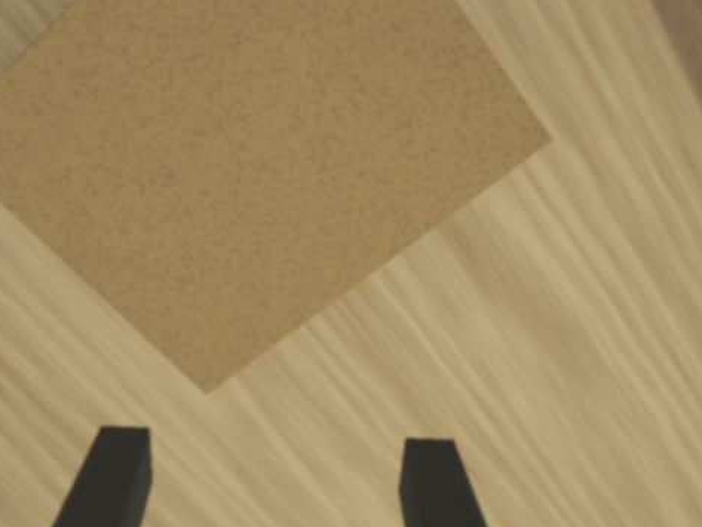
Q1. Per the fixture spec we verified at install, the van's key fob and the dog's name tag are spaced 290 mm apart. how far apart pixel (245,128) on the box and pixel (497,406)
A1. They're about 201 mm apart.

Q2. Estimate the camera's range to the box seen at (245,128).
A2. 293 mm.

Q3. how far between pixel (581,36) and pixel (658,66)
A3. Roughly 36 mm.

